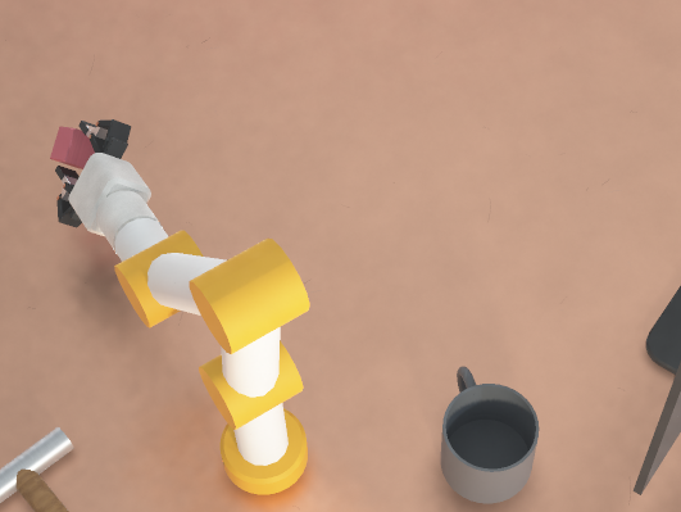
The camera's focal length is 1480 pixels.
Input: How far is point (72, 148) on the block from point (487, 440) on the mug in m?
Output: 0.5 m.
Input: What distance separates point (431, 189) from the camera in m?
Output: 1.6 m.
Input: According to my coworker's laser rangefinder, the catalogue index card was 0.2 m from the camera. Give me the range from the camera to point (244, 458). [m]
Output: 1.4 m.
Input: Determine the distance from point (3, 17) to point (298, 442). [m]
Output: 0.7 m.
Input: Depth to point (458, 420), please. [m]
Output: 1.5 m.
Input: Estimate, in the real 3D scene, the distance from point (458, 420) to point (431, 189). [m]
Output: 0.3 m.
